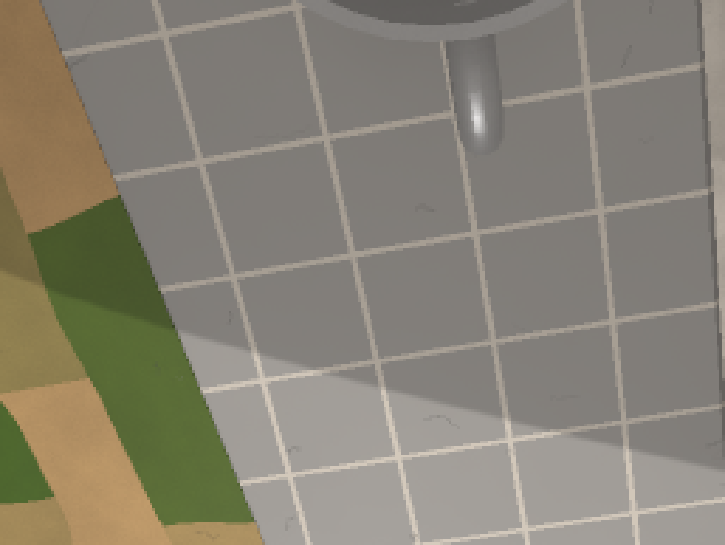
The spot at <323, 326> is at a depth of 14 in.
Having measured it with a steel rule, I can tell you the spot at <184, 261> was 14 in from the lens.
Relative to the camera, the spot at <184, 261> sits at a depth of 14 in.
